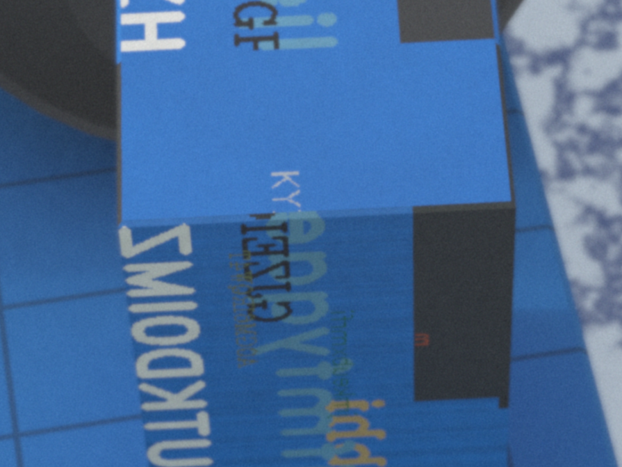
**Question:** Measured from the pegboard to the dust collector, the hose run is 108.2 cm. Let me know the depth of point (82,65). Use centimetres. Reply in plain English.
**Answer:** The camera is 70.6 cm from point (82,65).

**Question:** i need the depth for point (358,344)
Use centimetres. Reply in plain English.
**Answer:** It's 51.5 cm away.

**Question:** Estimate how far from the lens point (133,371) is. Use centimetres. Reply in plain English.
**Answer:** 66.5 cm from the camera.

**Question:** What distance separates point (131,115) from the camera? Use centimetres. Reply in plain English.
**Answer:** That's 50 cm.

